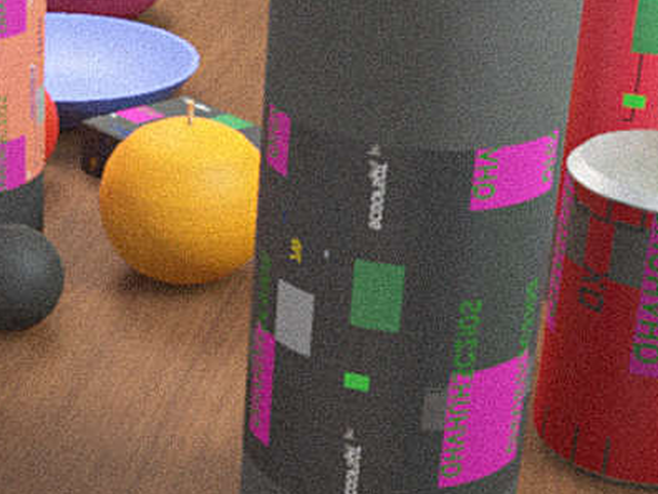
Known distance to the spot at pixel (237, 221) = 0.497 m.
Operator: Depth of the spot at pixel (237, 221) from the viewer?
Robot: 0.497 m
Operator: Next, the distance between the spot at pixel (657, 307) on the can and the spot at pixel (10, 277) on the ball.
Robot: Roughly 0.176 m
